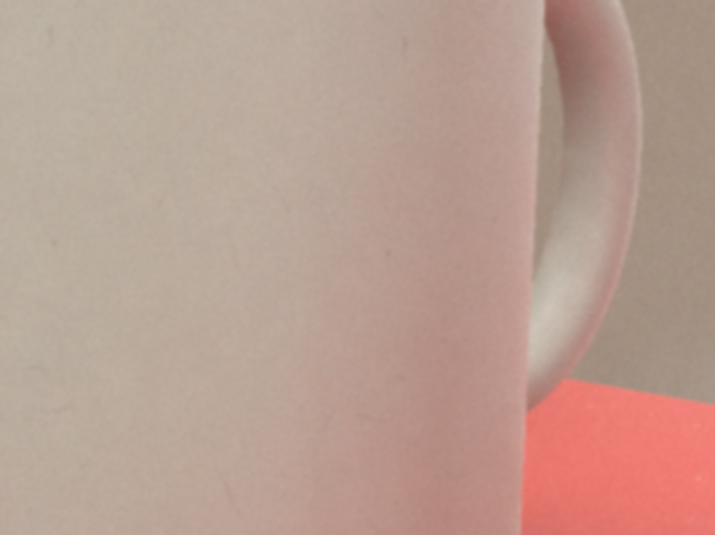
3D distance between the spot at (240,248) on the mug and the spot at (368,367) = 2 cm
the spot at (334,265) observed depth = 36 cm
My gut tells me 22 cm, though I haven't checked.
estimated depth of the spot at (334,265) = 36 cm
